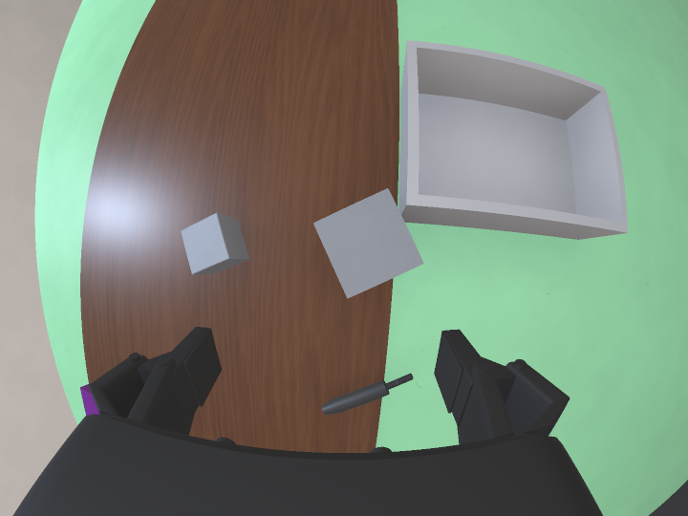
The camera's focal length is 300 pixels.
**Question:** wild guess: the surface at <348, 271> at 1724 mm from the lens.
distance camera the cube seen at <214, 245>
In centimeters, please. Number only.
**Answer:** 12.7

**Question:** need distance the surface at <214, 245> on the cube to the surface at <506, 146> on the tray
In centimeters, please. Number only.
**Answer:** 15.7

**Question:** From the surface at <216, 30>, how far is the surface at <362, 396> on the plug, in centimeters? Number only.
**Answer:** 25.7

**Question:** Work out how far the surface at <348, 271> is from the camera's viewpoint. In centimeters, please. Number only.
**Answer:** 11.1

